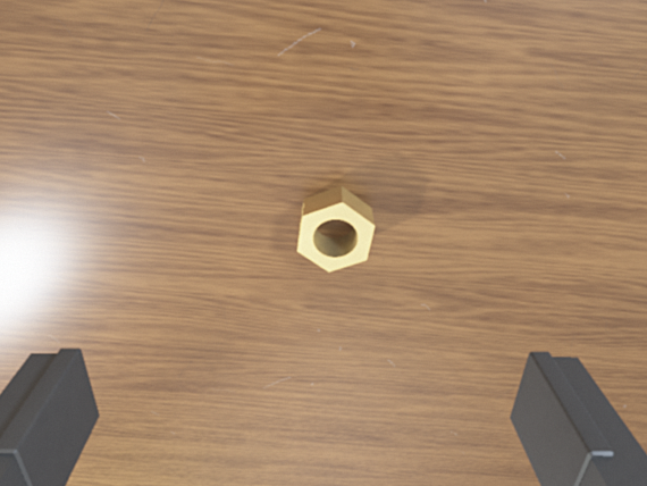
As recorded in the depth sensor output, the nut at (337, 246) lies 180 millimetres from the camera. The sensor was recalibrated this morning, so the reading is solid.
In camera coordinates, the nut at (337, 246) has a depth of 180 millimetres.
